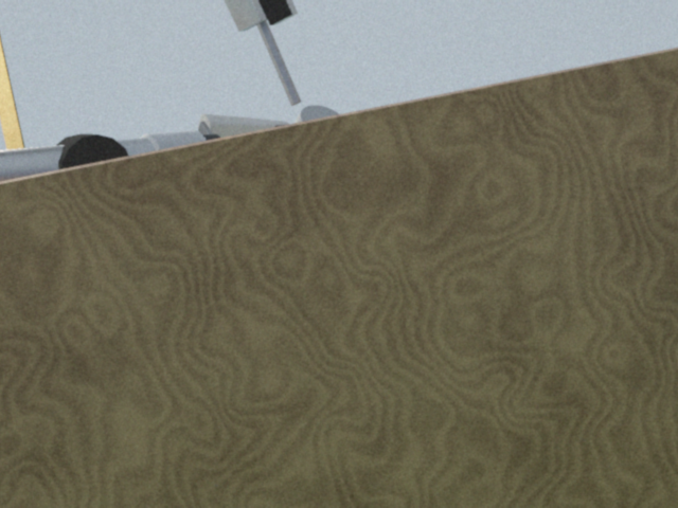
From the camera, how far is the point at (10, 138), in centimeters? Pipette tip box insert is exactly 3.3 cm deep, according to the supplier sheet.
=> 309.9 cm
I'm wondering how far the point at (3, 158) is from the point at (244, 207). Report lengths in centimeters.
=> 76 cm
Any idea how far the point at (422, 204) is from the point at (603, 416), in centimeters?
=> 17.9 cm
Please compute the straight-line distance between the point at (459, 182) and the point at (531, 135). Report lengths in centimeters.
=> 5.2 cm
